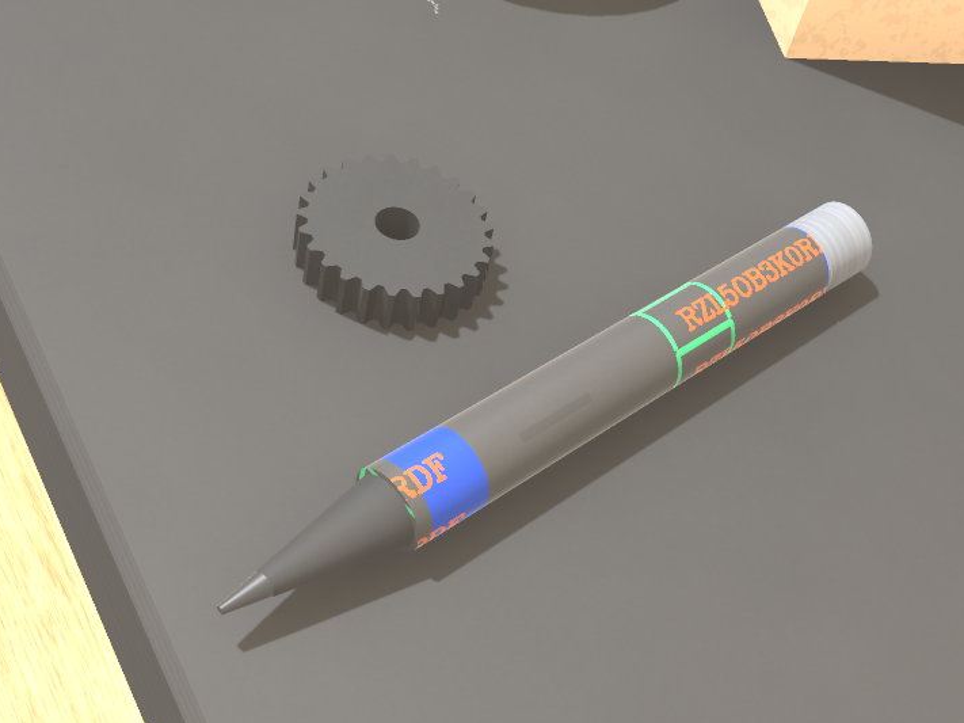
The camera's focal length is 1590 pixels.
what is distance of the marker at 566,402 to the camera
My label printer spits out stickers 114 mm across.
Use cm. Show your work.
Actual size ~ 1.3 cm
Edge pixels: (519, 379), (564, 455)
Size in the image = sqrt((564 - 519)**2 + (455 - 379)**2) = 88 px
Distance from the camera = focal length * actual size / size in the image = 1590 * 1.3 / 88 = 23.5 cm
